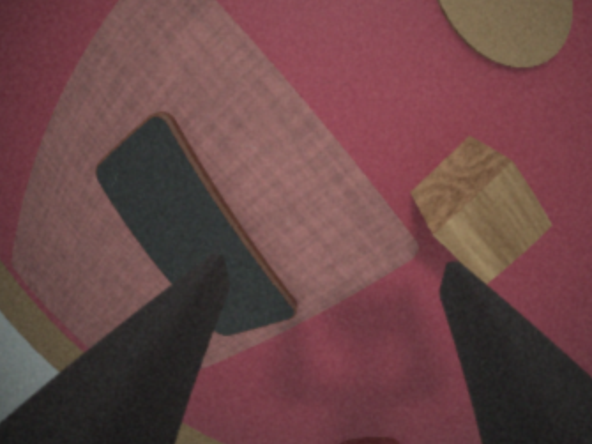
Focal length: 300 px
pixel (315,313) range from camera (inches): 8.1
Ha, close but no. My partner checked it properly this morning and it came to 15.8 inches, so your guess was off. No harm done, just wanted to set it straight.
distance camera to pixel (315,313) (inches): 15.8
